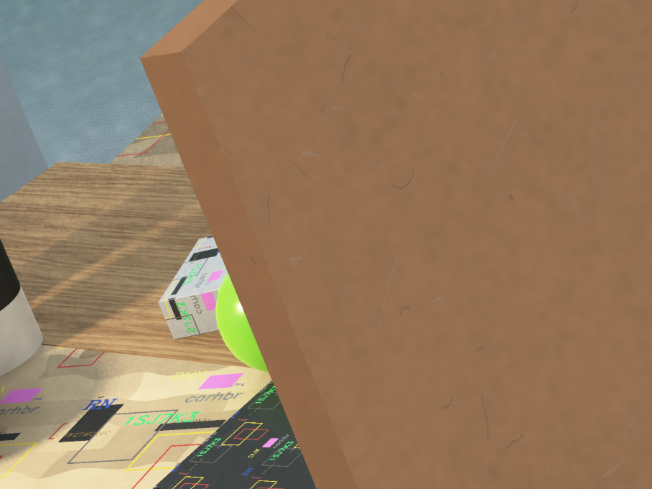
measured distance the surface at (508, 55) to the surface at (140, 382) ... 2.2 feet
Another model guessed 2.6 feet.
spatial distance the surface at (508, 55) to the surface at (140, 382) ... 2.2 feet
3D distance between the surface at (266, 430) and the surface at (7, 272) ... 1.1 feet
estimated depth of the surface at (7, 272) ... 6.9 feet
